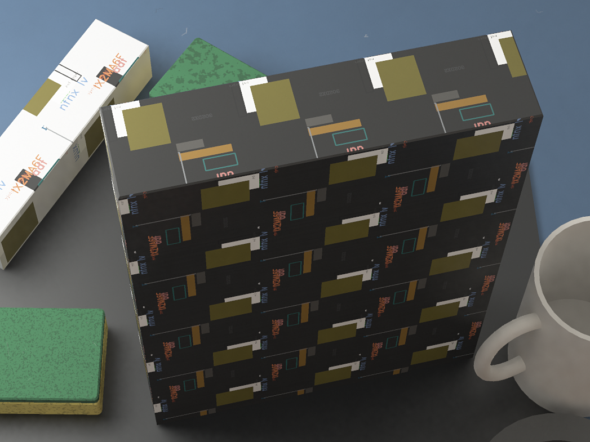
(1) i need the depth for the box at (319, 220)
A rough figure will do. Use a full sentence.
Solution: The camera sees the box at (319, 220) at a depth of 77 centimetres.
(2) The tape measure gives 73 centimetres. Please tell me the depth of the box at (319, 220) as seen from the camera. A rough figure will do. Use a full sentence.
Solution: Relative to the camera, the box at (319, 220) sits at a depth of 73 centimetres.
